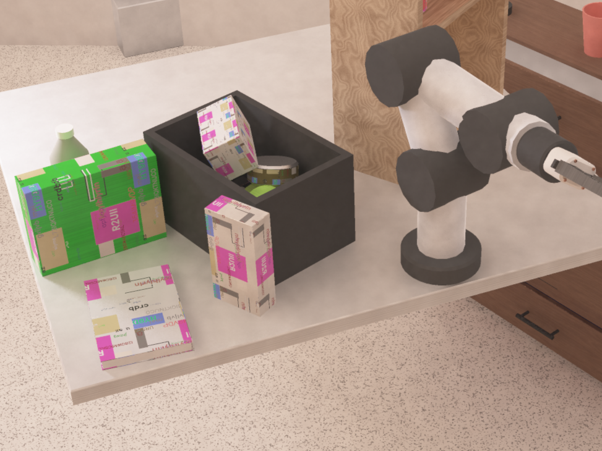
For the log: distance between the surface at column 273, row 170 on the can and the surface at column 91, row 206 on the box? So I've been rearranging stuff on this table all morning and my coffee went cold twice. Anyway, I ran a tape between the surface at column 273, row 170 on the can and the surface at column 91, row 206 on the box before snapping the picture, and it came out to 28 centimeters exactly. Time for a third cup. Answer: As the crow flies, the surface at column 273, row 170 on the can to the surface at column 91, row 206 on the box is 28 centimeters.
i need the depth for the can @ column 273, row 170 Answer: The can @ column 273, row 170 has a depth from the camera of 181 centimeters.
